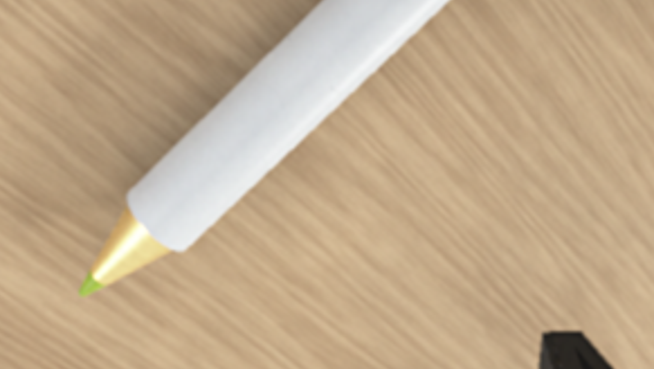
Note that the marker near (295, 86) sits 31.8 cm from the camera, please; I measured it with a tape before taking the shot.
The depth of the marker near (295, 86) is 31.8 cm.
